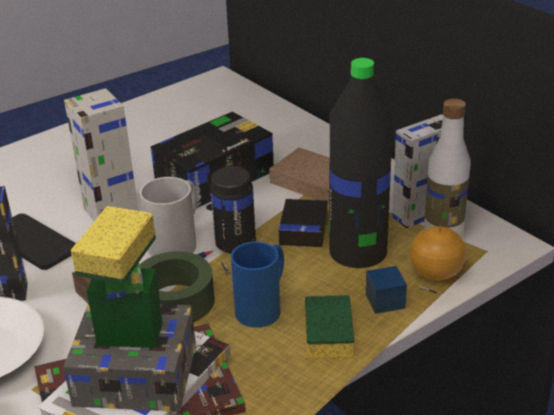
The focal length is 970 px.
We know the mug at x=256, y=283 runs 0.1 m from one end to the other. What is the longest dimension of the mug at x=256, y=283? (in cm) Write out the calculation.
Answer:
Actual size ≈ 10.0 cm (your figure)
So the length is 10.0 cm.
